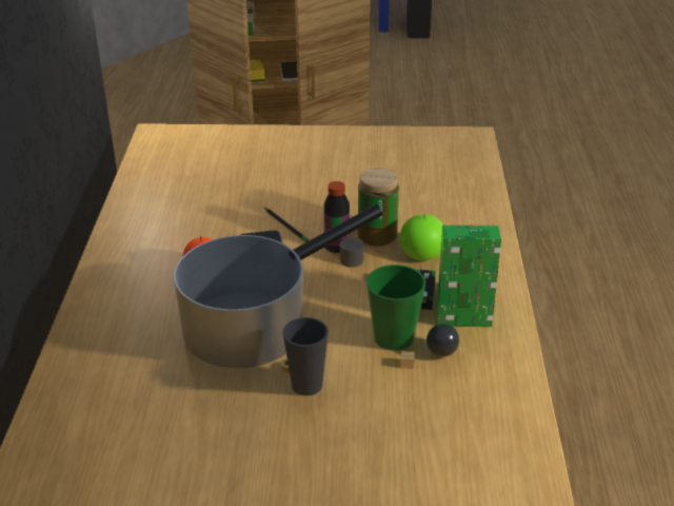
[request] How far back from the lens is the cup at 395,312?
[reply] 1.49m
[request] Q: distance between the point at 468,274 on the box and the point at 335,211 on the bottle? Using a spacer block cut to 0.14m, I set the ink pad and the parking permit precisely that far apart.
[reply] 0.3m
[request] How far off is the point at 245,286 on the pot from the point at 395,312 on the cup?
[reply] 0.3m
